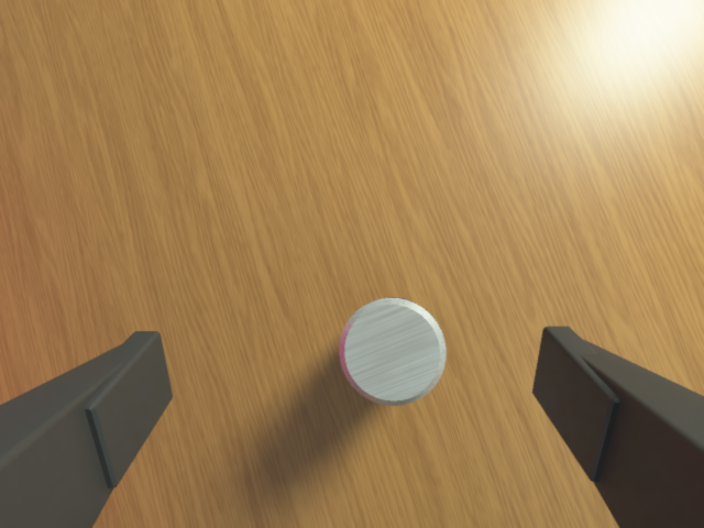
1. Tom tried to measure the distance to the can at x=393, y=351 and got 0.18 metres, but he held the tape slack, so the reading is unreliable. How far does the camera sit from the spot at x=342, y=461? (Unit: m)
0.36 metres
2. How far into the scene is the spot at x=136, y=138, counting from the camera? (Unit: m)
0.41 metres
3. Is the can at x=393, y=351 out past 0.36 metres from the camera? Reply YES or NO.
NO
